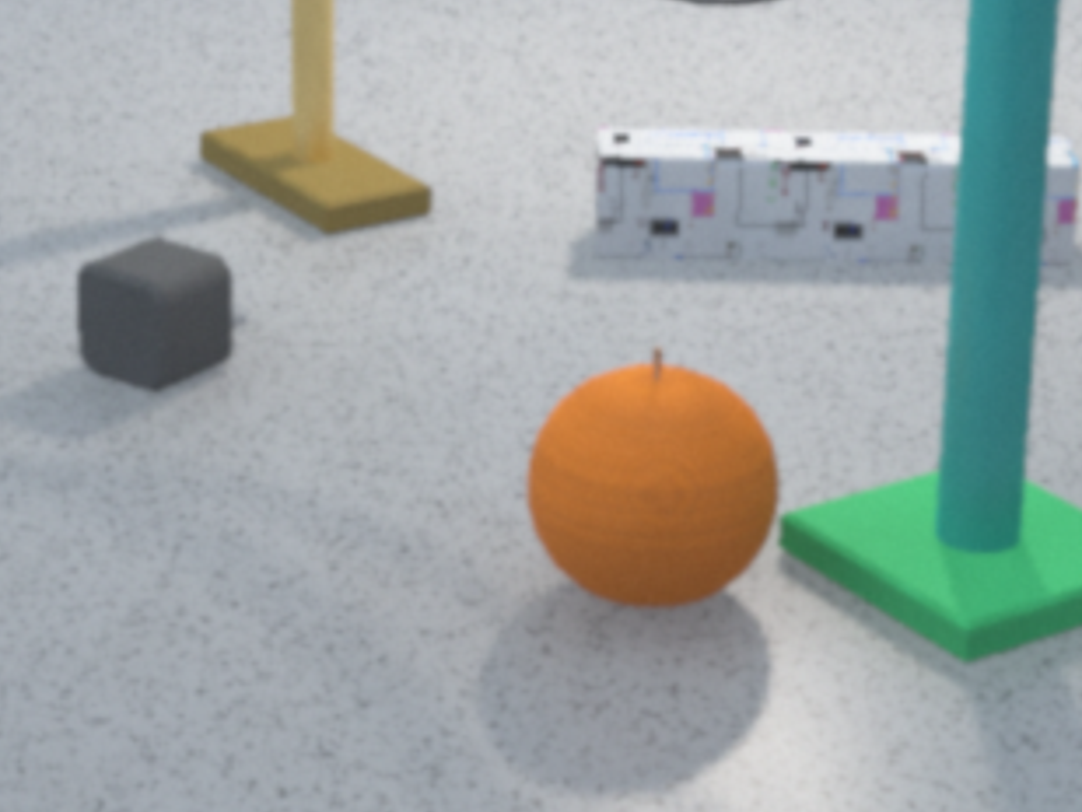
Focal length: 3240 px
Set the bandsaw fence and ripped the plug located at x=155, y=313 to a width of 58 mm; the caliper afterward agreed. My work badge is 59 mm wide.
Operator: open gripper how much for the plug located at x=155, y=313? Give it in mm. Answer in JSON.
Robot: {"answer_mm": 58}
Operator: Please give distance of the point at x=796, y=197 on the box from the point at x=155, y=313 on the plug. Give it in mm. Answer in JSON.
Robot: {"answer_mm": 278}
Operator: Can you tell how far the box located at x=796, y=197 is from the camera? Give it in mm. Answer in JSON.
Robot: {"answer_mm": 1284}
